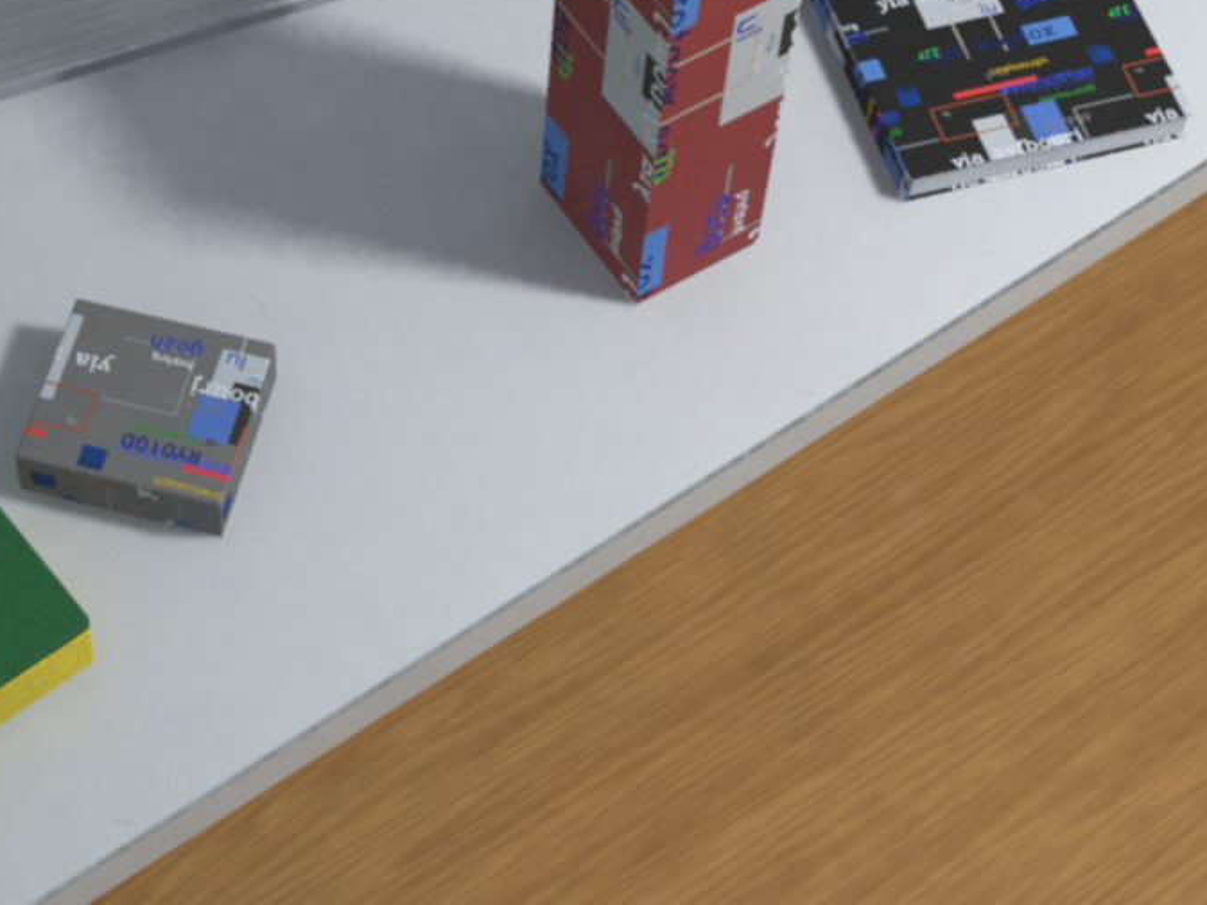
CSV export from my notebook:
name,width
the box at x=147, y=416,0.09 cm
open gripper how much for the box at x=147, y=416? 0.09 cm can't be right. It looks like about 0.09 meters.
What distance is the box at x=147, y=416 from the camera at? 1.34 meters.
